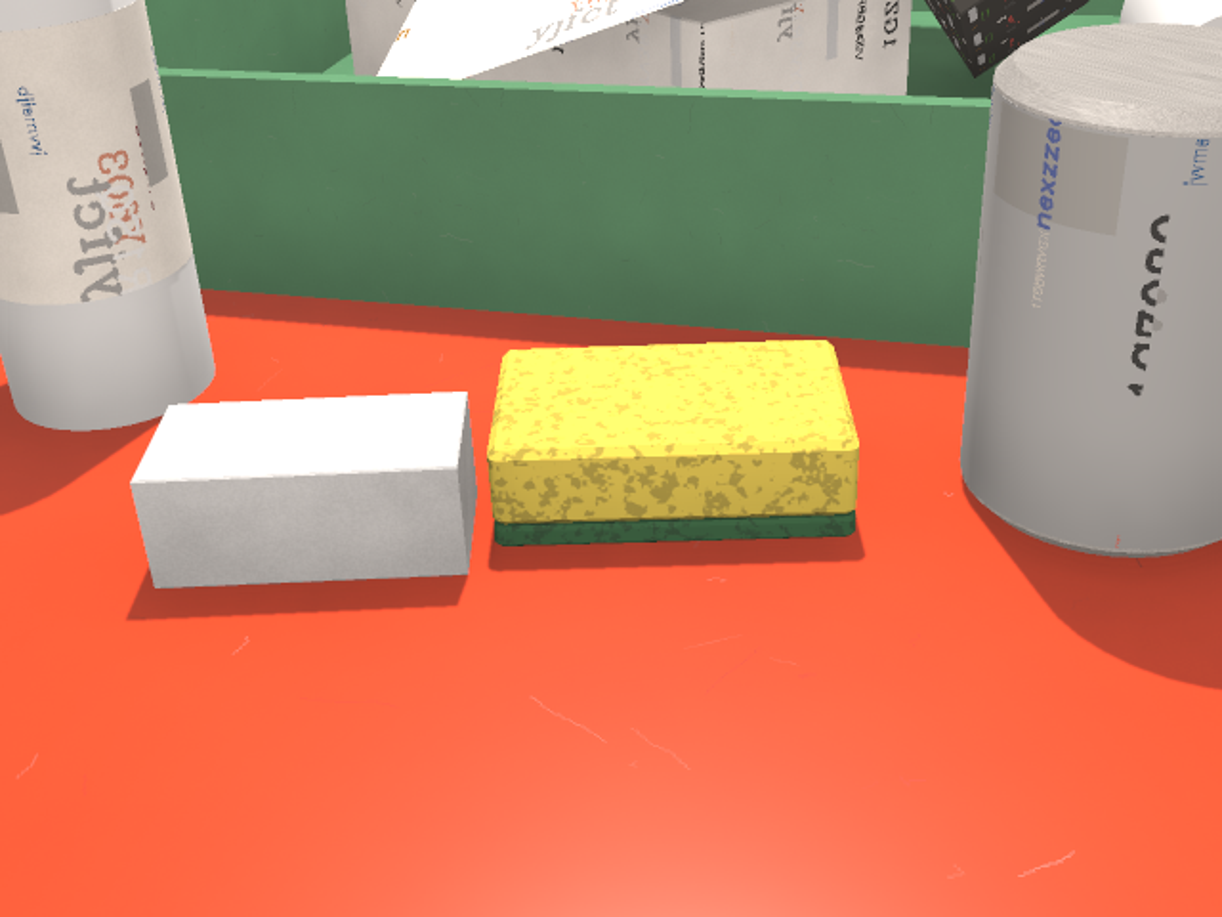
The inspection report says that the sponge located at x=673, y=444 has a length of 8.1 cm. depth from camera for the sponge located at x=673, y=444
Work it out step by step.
True size = 8.1 cm, as given
Edge pixels: (489, 448), (855, 437)
Apparent size = sqrt((855 - 489)^2 + (448 - 437)^2) = 366 px
Focal length ≈ 1510 px
Distance = focal length * true size / apparent size = 1510 * 8.1 / 366 = 33.4 cm
